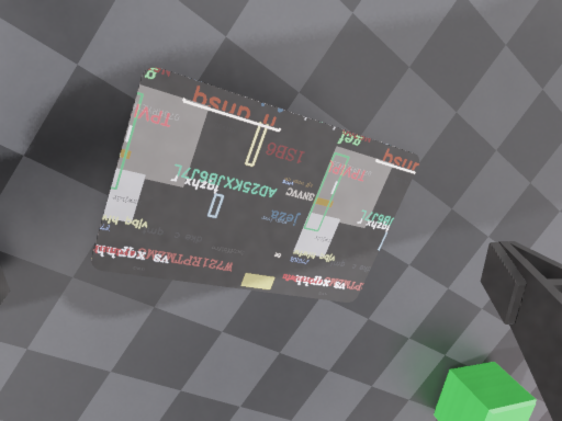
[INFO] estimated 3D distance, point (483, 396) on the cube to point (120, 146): 162 mm.
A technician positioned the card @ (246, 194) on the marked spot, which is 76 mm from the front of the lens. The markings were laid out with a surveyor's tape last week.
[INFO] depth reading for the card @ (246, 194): 76 mm.
